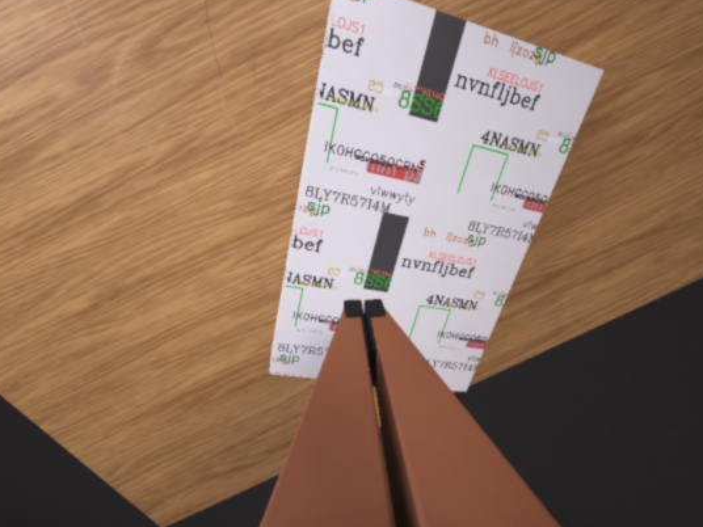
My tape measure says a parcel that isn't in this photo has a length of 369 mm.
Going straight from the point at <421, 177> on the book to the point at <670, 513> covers 2572 mm.
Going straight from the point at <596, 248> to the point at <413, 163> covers 198 mm.
